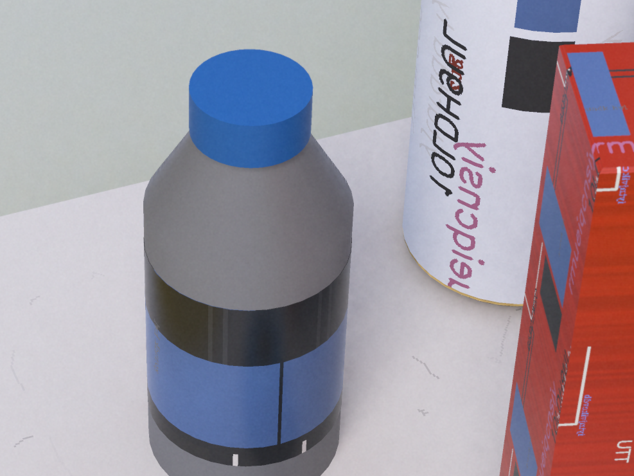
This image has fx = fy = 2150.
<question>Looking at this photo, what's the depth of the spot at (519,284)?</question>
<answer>Depth: 62.9 centimeters.</answer>
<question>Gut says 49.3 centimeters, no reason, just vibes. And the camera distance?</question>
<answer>62.9 centimeters.</answer>
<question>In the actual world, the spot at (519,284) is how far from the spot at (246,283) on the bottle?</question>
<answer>They're about 12.9 centimeters apart.</answer>
